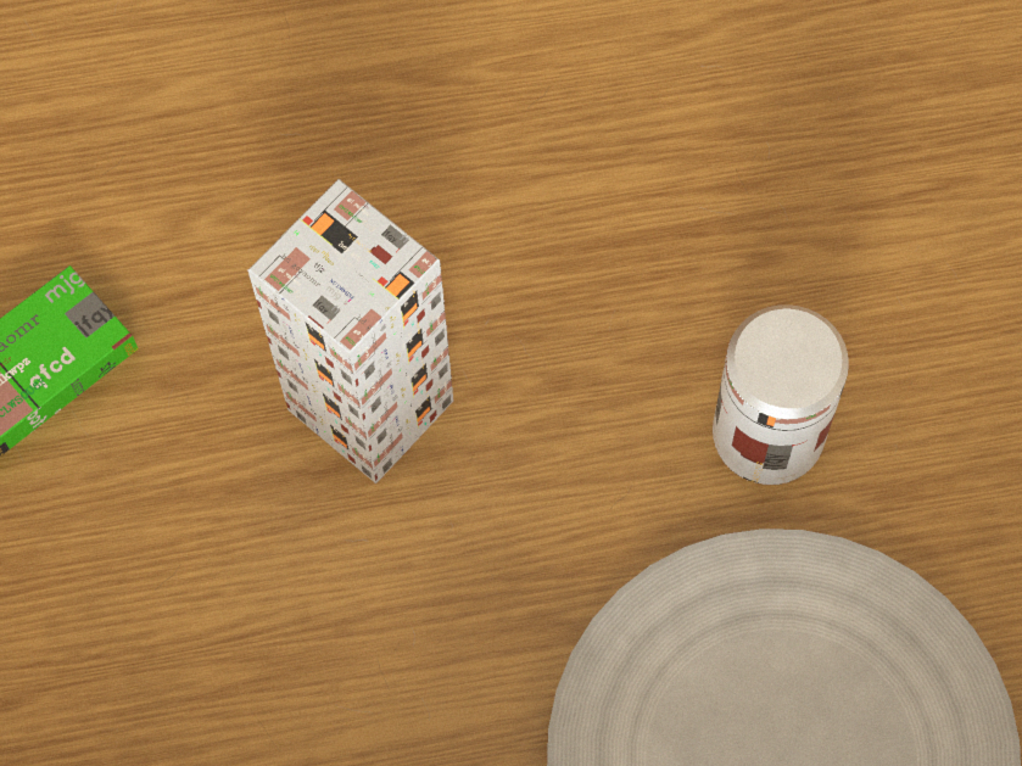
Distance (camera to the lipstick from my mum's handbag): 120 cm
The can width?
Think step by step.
Depth ≈ 130.0 cm
Edges: (722, 376), (833, 413)
Size in pixels = sqrt((833 - 722)^2 + (413 - 376)^2) = 117 px
Focal length ≈ 2410 px
True size = depth * size in pixels / focal length = 130.0 * 117 / 2410 = 6.3 cm
